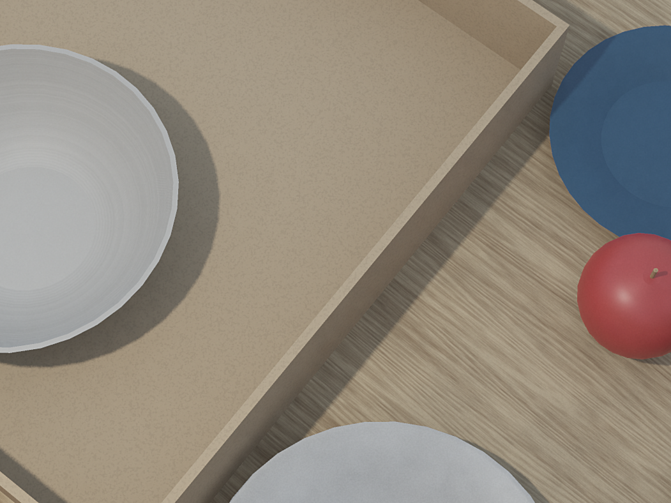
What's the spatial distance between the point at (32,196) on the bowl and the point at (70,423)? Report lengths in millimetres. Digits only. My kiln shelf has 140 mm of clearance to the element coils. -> 141
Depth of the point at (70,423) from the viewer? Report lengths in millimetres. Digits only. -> 861
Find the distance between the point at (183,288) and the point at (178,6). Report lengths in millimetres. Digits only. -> 189
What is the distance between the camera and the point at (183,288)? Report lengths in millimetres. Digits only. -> 890
